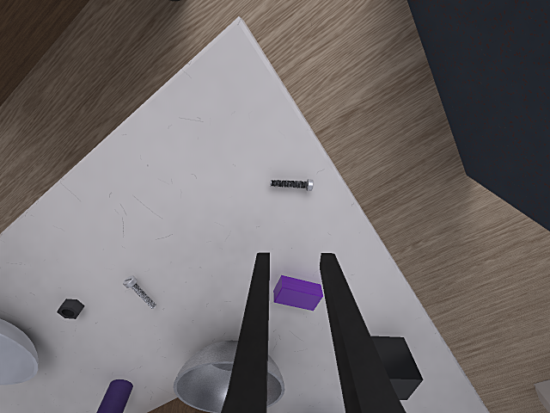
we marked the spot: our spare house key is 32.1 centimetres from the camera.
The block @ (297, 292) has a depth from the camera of 21.4 centimetres.
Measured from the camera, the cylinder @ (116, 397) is 29.3 centimetres away.
